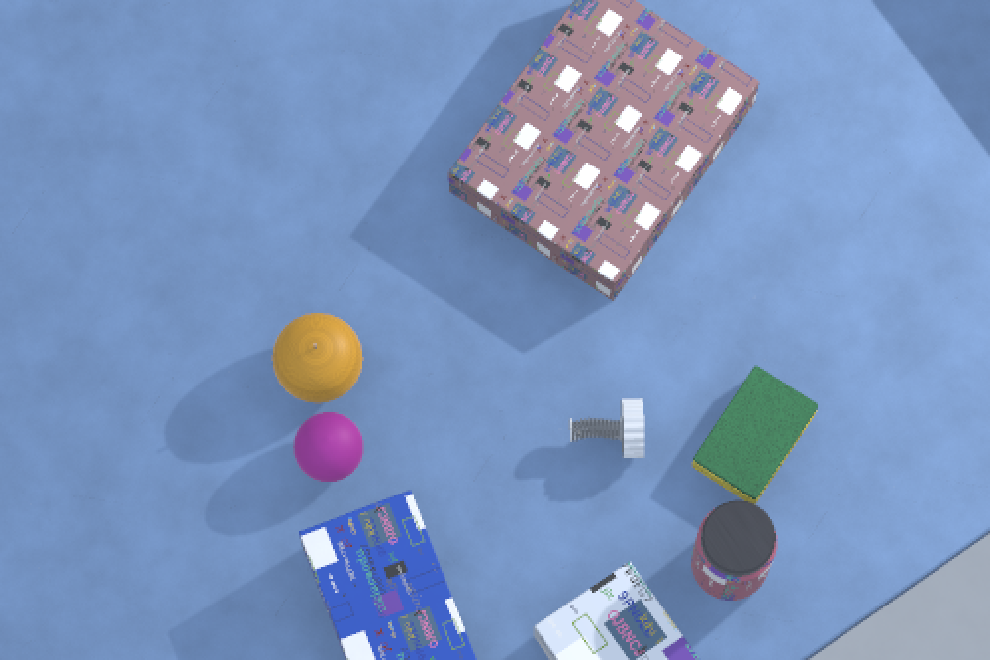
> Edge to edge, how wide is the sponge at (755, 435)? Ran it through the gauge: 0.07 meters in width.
0.07 meters
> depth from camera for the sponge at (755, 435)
about 3.23 meters
